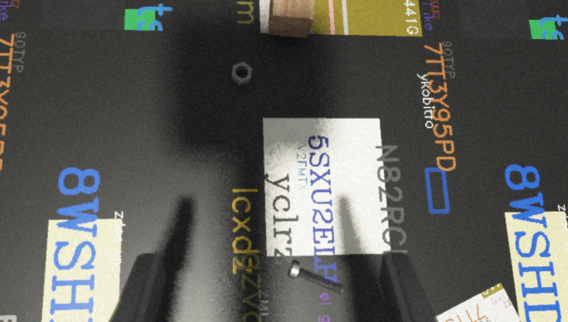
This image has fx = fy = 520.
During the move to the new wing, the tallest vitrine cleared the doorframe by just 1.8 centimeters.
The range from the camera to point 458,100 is 27.9 centimeters.
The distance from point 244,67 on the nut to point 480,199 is 13.8 centimeters.
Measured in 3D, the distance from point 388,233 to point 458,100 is 8.3 centimeters.
